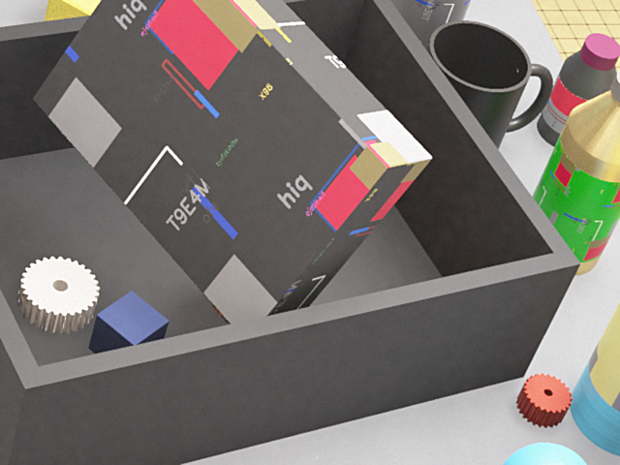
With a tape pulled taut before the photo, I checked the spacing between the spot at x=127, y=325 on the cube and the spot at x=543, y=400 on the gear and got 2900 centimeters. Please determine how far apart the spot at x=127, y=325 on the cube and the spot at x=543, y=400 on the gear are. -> That 2900 centimeters doesn't fit this picture. I'd estimate 29.7 centimeters.
